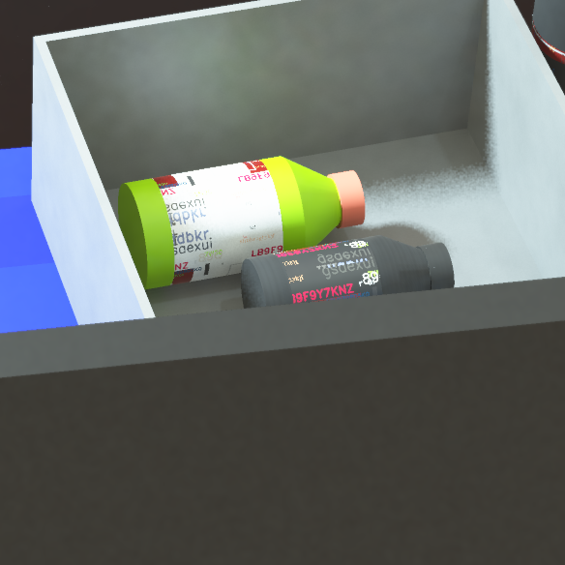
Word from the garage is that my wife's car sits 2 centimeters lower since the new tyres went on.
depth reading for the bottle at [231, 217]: 193 centimeters.
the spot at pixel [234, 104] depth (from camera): 200 centimeters.
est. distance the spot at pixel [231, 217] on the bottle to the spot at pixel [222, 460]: 72 centimeters.
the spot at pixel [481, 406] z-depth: 122 centimeters.
